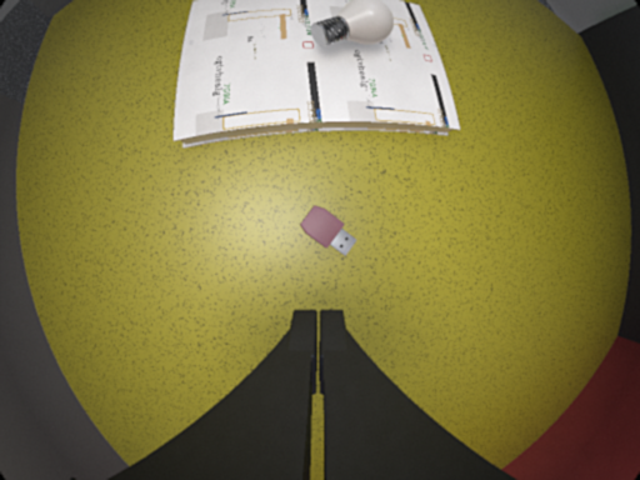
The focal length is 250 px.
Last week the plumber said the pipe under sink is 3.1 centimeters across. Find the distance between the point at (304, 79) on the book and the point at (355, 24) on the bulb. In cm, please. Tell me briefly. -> Roughly 4.7 centimeters in a straight line.
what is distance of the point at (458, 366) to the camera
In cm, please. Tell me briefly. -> That's 17.6 centimeters.
